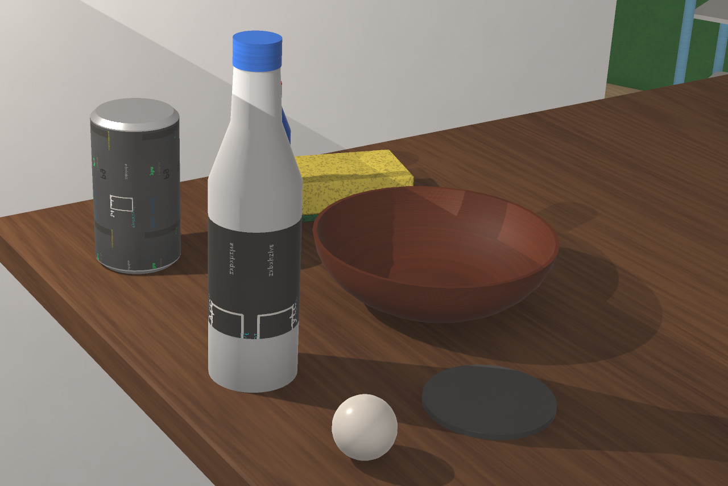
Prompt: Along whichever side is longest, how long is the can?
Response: About 13.4 cm.

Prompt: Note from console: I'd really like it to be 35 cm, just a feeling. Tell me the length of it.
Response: About 13.4 cm.

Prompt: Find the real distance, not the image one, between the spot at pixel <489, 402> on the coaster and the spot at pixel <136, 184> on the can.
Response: About 31.5 cm.

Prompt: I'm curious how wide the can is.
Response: About 6.5 cm.

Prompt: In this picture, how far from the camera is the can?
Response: About 101 cm.

